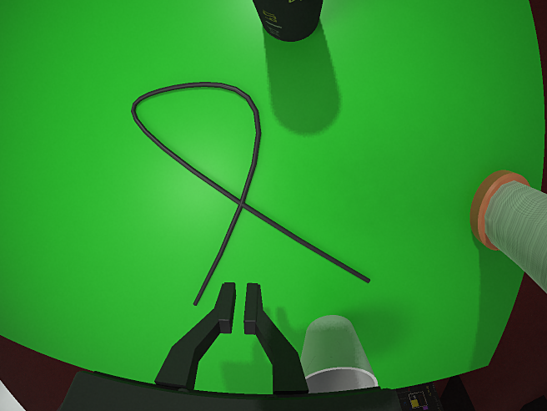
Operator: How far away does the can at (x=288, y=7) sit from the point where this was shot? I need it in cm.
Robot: about 14.2 centimetres
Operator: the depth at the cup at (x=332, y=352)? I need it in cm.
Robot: about 23.9 centimetres
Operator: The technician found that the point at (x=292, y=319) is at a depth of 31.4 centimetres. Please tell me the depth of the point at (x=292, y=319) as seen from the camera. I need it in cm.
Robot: 31.4 centimetres
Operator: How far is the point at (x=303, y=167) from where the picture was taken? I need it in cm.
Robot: about 26 centimetres
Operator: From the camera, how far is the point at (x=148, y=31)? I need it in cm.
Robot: about 23 centimetres
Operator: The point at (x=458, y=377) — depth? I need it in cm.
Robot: about 114.9 centimetres
